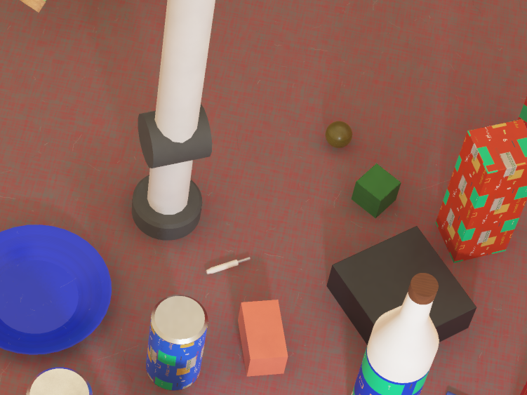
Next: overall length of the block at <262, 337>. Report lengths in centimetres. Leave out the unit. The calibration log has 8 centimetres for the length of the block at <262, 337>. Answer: 8
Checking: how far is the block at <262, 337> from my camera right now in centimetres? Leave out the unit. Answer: 181
